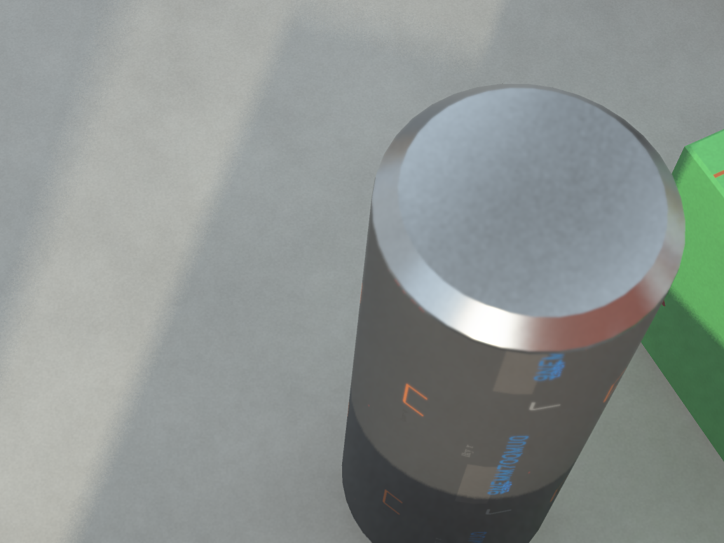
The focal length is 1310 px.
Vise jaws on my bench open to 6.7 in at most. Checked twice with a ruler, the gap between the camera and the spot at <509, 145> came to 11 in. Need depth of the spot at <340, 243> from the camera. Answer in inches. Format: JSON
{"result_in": 18.2}

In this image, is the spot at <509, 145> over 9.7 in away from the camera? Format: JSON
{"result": true}

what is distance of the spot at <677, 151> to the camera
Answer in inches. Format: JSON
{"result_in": 19.3}

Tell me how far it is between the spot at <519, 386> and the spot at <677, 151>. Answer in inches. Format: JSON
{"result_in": 9.4}

